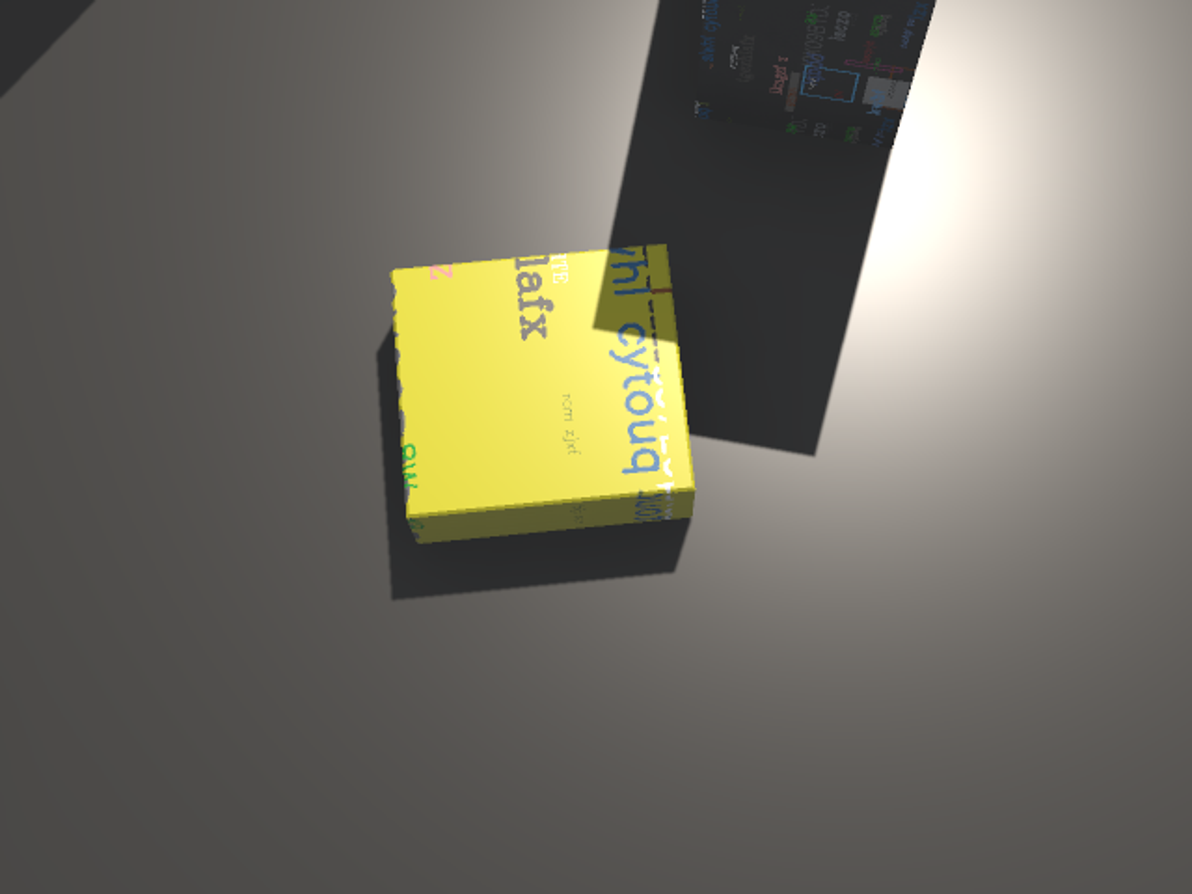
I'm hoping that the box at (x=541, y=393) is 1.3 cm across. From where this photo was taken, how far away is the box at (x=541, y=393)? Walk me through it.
Physical size ~ 7.5 cm
Endpoints: (399, 407), (679, 380)
Apparent size = sqrt((679 - 399)**2 + (407 - 380)**2) = 281 px
Focal length ~ 1810 px
Distance from the camera = focal length * physical size / apparent size = 1810 * 7.5 / 281 = 48.3 cm
